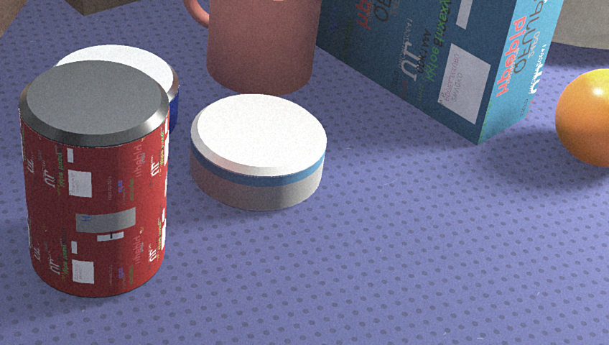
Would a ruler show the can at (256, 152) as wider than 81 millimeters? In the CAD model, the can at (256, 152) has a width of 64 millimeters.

No

